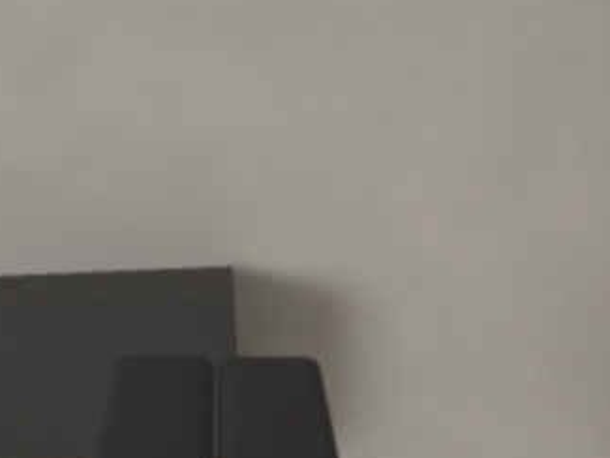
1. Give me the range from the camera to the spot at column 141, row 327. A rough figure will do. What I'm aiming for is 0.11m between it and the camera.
0.19m.
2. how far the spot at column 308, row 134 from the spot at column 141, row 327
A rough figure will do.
0.05m.
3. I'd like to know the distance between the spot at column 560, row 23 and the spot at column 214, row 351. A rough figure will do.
0.1m.
